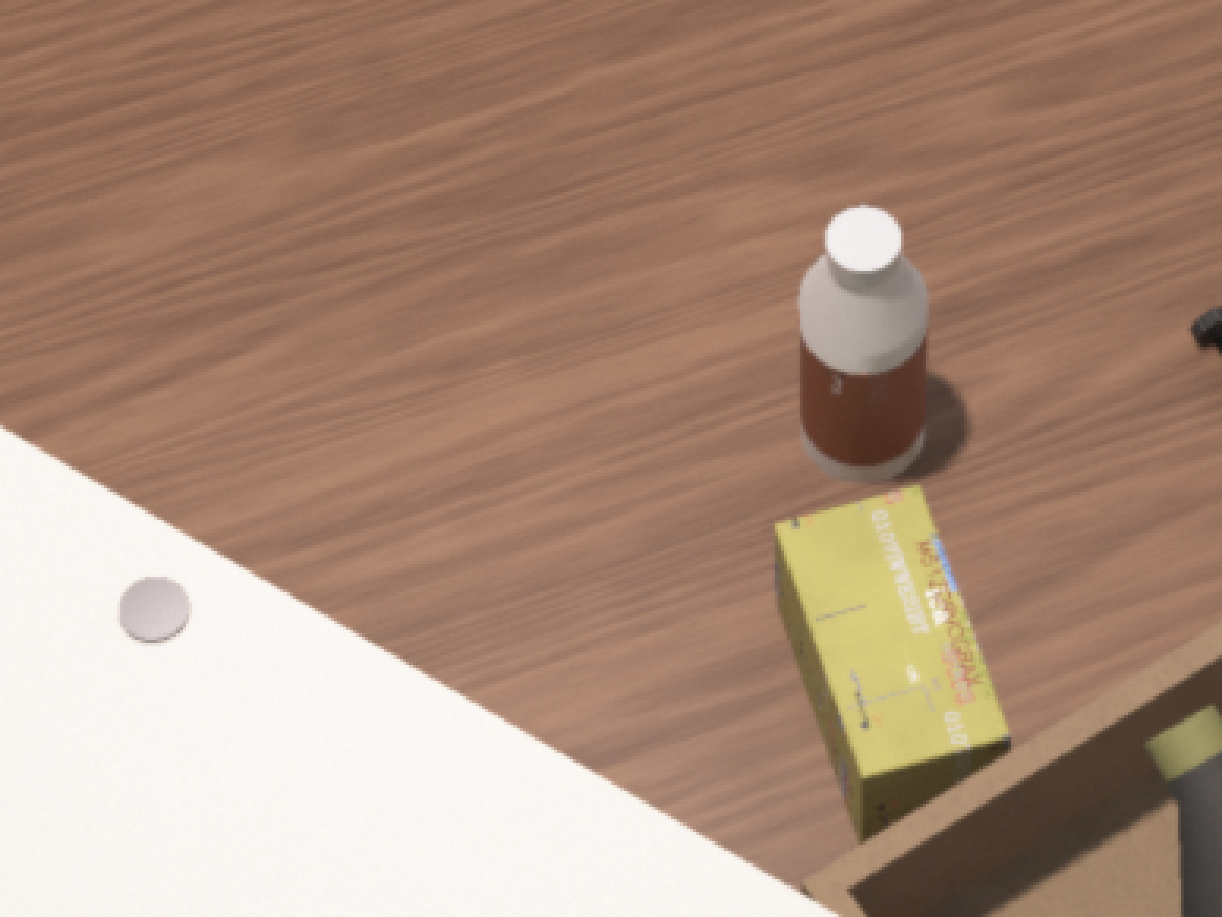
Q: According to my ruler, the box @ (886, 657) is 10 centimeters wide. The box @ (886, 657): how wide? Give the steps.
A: Real size ≈ 10.0 cm (from the question)
There's nothing to calculate: the width is 10.0 cm.
